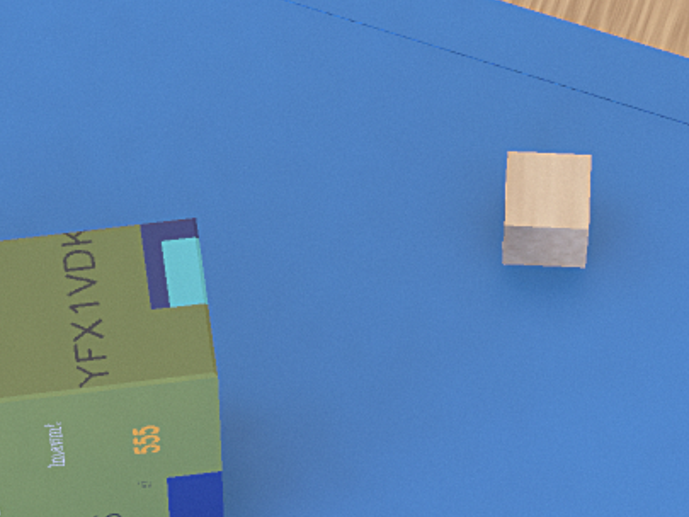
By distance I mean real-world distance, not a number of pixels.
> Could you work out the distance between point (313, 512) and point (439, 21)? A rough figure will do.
roughly 13 cm
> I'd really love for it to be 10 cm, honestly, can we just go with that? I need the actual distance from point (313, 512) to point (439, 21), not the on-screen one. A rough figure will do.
roughly 13 cm
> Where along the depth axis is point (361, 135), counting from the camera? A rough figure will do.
roughly 123 cm
